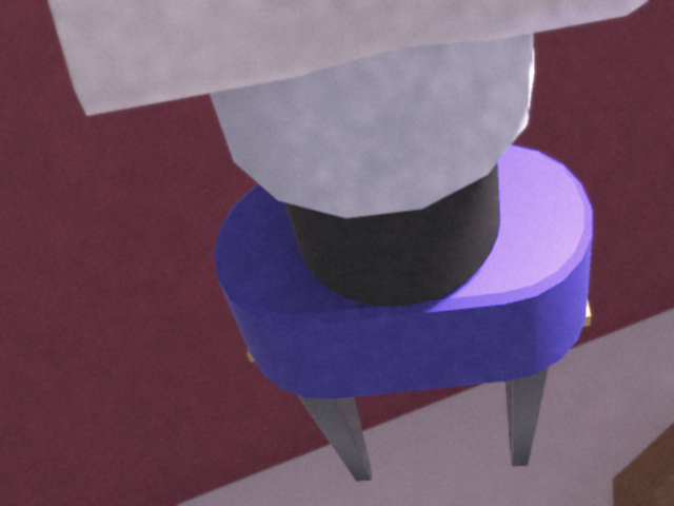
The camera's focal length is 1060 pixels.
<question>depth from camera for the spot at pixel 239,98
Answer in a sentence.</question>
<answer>That's 19.3cm.</answer>
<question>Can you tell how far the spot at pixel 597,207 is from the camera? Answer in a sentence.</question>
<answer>The depth is 278.4cm.</answer>
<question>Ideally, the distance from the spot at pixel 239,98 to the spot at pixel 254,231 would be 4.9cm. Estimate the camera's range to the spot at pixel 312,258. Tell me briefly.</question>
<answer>Approximately 25cm.</answer>
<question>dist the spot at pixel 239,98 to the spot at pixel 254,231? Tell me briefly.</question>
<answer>approx 8.3cm</answer>
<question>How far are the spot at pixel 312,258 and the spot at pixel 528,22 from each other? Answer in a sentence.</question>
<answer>My estimate is 9.3cm.</answer>
